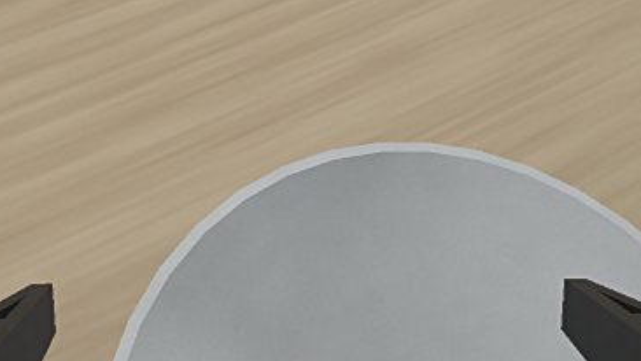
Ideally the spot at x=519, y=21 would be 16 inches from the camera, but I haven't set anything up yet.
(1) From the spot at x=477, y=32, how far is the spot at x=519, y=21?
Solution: Around 0.8 inches, point to point.
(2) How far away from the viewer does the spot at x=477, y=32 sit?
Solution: Looks like 11.8 inches.
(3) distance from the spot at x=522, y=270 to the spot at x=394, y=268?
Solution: About 1.5 inches, straight-line.
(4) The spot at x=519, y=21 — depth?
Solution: It's roughly 12.1 inches from the lens.
